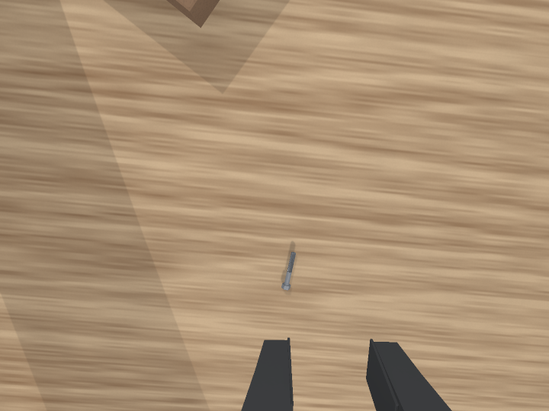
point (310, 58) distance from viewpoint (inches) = 7.6
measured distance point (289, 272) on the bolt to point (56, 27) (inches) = 7.1
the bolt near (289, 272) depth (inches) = 8.5
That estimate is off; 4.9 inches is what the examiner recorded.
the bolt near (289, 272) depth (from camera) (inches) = 4.9
